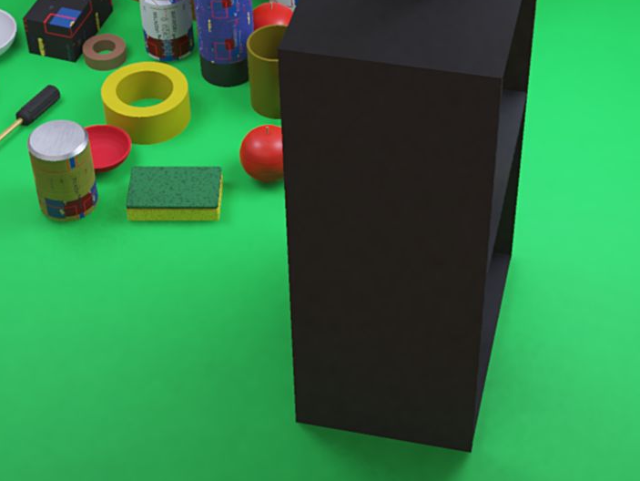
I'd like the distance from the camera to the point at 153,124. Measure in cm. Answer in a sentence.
The point at 153,124 sits 199cm from the camera.
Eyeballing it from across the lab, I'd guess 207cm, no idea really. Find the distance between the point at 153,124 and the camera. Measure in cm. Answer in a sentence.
The point at 153,124 is at a depth of 199cm.
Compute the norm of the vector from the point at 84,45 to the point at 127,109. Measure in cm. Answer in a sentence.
The vector from the point at 84,45 to the point at 127,109 has a length of 19cm.
